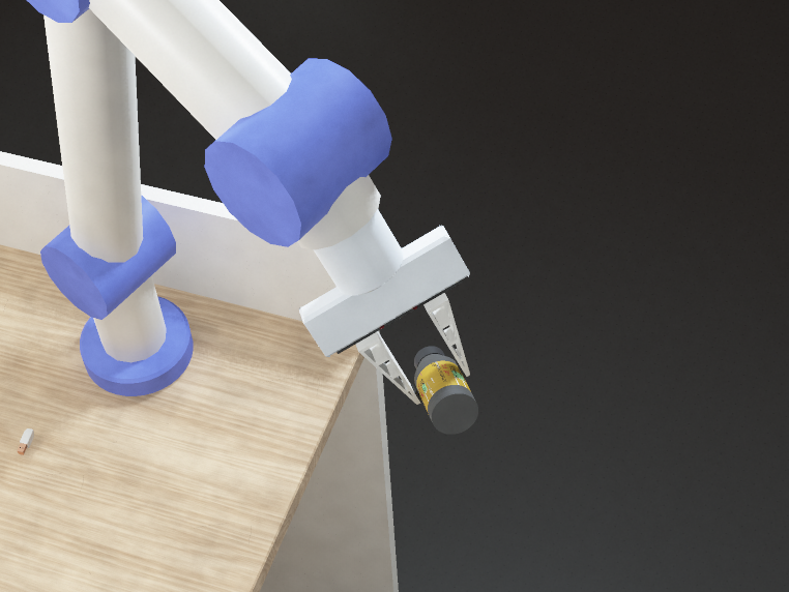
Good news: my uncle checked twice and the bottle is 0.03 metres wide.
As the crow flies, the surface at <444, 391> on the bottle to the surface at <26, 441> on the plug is 0.47 metres.
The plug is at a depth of 1.29 metres.
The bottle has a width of 0.03 metres.
